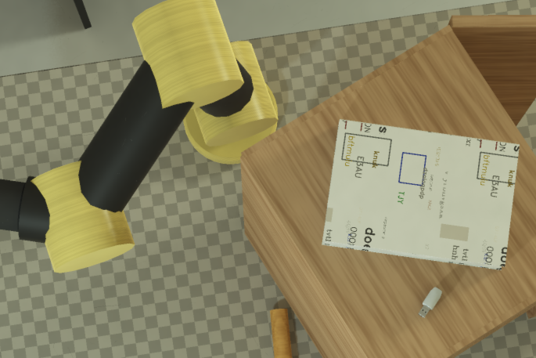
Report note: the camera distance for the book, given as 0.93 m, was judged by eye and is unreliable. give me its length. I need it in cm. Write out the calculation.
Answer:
Distance from the camera ≈ 196.9 cm
Edge pixels: (330, 181), (511, 207)
Apparent size = √((511 − 330)² + (207 − 181)²) = 183 px
Focal length ≈ 1810 px
True size = distance from the camera × apparent size / focal length = 196.9 × 183 / 1810 = 19.9 cm
